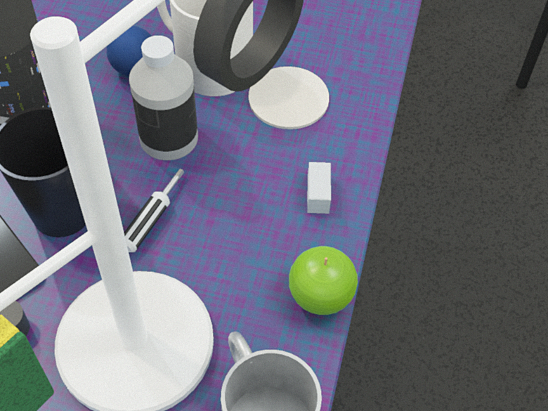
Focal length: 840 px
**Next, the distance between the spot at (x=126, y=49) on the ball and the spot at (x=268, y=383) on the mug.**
Looks like 40.5 cm.

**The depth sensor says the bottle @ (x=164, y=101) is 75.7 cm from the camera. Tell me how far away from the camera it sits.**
The depth is 75.7 cm.

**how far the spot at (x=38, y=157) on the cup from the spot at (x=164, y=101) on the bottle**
I get 12.5 cm.

